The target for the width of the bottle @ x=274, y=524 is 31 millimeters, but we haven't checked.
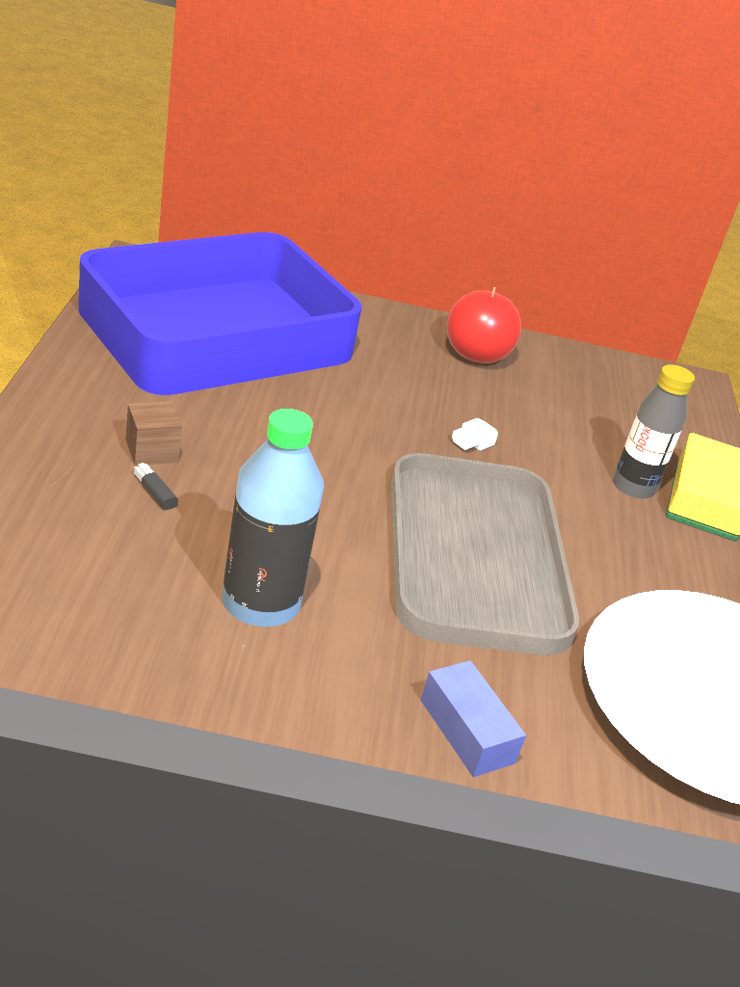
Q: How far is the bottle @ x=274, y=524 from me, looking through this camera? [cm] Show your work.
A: True size ≈ 5.9 cm
Edge pixels: (233, 511), (316, 523)
Apparent size = sqrt((316 - 233)^2 + (523 - 511)^2) = 84 px
Focal length ≈ 1140 px
Depth = focal length * true size / apparent size = 1140 * 5.9 / 84 = 80.1 cm
